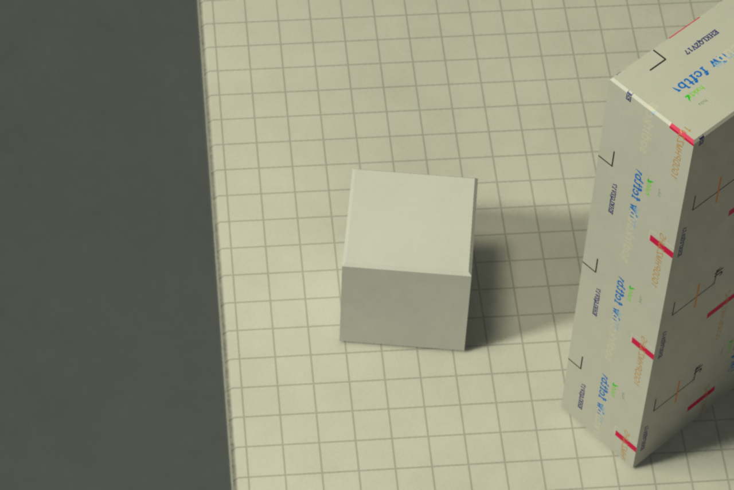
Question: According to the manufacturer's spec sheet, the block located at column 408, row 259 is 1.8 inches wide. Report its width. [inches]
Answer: 1.8 inches

